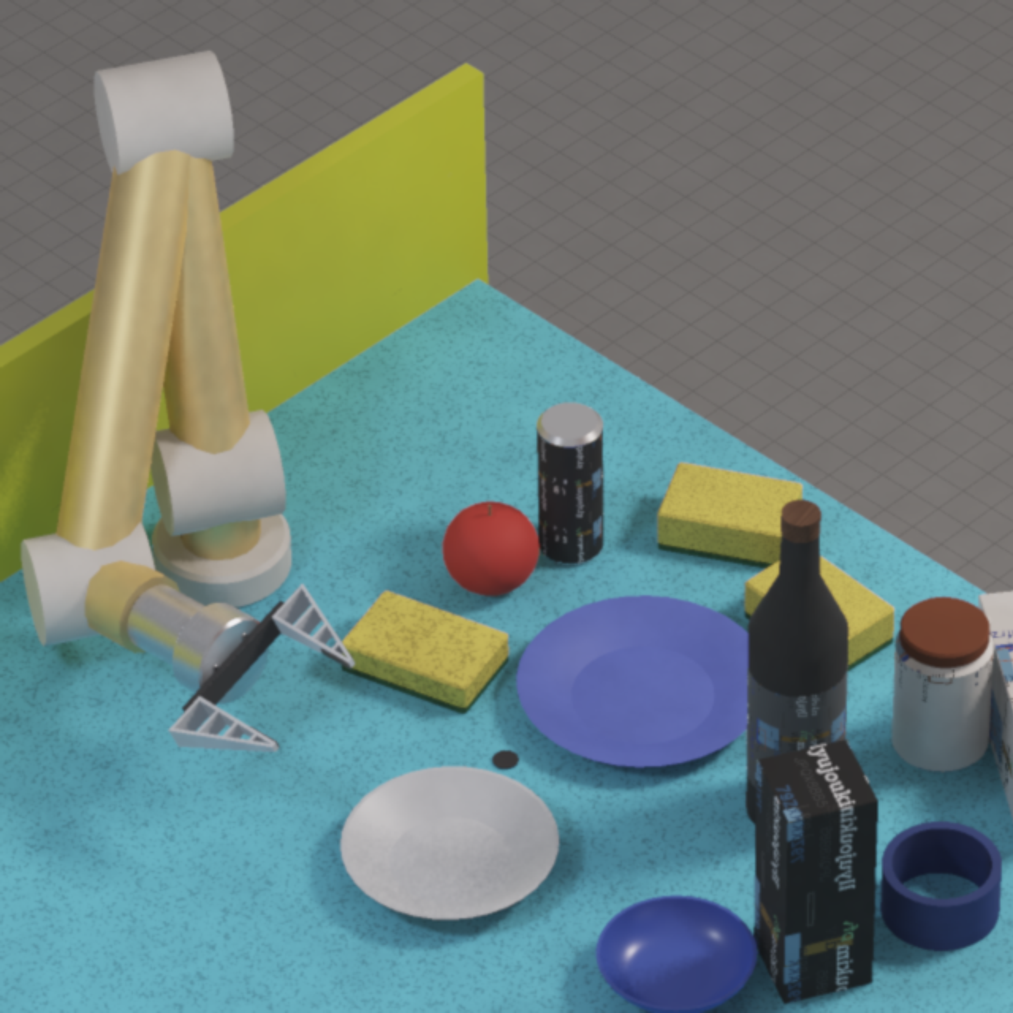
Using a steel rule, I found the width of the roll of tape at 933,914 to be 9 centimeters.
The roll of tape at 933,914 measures 9 centimeters across.
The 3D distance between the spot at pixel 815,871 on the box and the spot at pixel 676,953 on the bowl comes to 17 centimeters.
